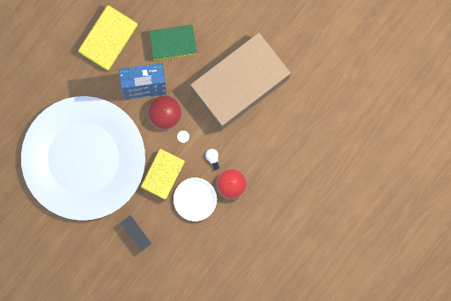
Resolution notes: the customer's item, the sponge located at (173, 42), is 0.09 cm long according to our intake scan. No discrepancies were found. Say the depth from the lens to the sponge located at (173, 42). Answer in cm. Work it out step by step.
0.09 cm can't be right, so I'll go by the picture.
Physical size ≈ 8.5 cm
Edge pixels: (152, 46), (193, 40)
Apparent size = √((193 - 152)² + (46 - 40)²) = 41 px
Focal length ≈ 1840 px
Distance from the camera = focal length · physical size / apparent size = 1840 · 8.5 / 41 = 381.5 cm
